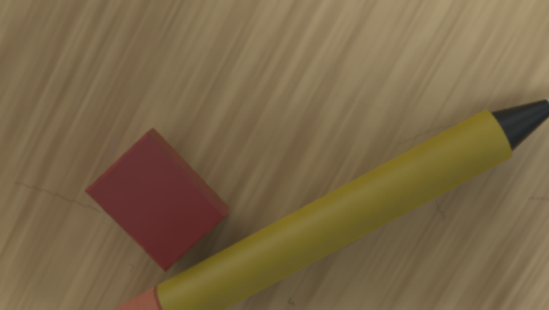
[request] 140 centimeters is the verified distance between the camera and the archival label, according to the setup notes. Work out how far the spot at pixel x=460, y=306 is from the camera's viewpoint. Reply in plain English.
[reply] It's 19.7 centimeters away.
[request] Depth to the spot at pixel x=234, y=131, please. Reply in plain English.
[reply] Its depth is about 19.1 centimeters.
